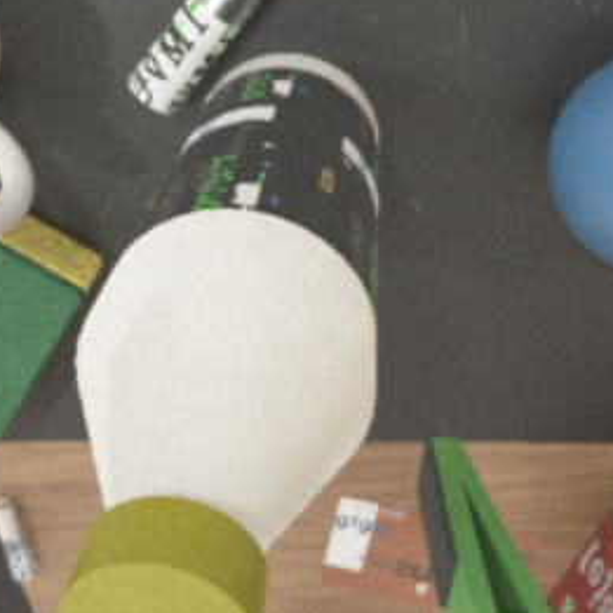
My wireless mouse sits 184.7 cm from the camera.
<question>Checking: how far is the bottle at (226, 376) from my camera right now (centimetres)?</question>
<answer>15.3 cm</answer>
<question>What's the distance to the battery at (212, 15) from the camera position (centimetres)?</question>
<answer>25.9 cm</answer>
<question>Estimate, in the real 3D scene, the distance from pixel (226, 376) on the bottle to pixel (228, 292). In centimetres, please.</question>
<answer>1.7 cm</answer>
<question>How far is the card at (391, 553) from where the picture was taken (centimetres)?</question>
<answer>39.7 cm</answer>
